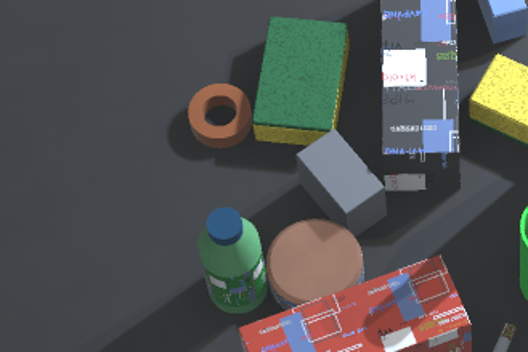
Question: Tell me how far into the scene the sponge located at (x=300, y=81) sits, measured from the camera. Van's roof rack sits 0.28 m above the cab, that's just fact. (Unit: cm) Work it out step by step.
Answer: Physical span ≈ 7.4 cm
Opposite edges: (260, 75), (341, 88)
Span in pixels = sqrt((341 - 260)^2 + (88 - 75)^2) = 82 px
Focal length ≈ 2610 px
Distance from the camera = focal length * physical span / span in pixels = 2610 * 7.4 / 82 = 235.5 cm
